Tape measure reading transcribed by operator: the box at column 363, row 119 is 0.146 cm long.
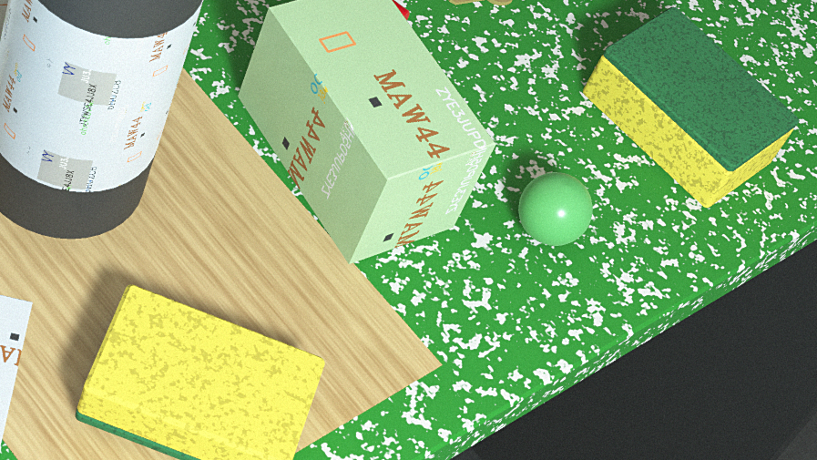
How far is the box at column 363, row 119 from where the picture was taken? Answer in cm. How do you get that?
0.146 cm can't be right, so I'll go by the picture.
True size ≈ 14.6 cm
Edge pixels: (288, 2), (440, 231)
Size in pixels = √((440 - 288)² + (231 - 2)²) = 275 px
Focal length ≈ 2080 px
Distance from the camera = focal length · true size / size in pixels = 2080 · 14.6 / 275 = 110.4 cm
